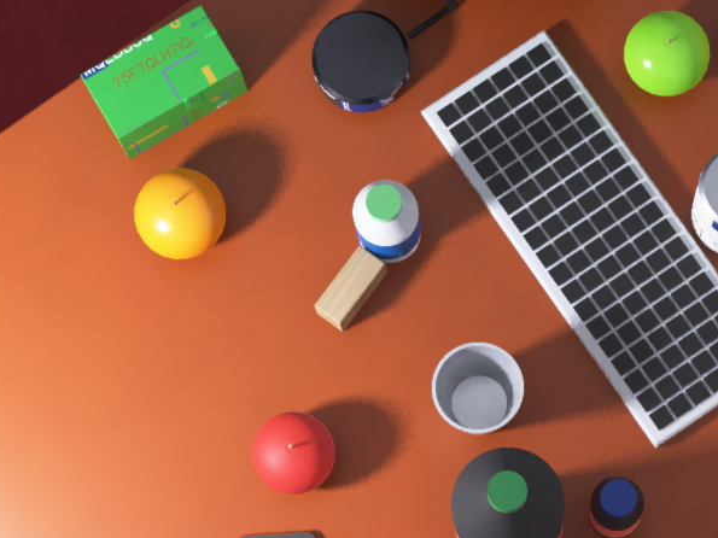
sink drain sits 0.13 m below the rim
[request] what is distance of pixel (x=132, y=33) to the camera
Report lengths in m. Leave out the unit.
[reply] 3.49
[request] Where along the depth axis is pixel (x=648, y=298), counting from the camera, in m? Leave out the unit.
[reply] 2.52
